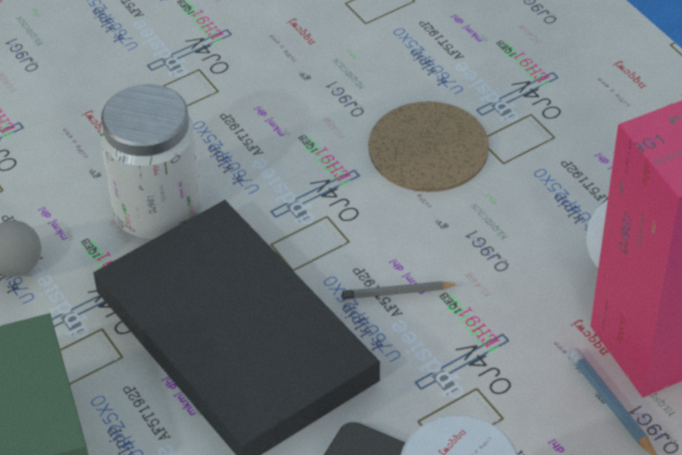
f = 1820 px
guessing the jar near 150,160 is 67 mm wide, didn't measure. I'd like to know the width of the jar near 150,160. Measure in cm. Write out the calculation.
Distance from the camera ≈ 135.1 cm
Edges: (105, 167), (195, 154)
Apparent size = √((195 - 105)² + (167 - 154)²) = 91 px
True size = distance from the camera × apparent size / focal length = 135.1 × 91 / 1820 = 6.8 cm
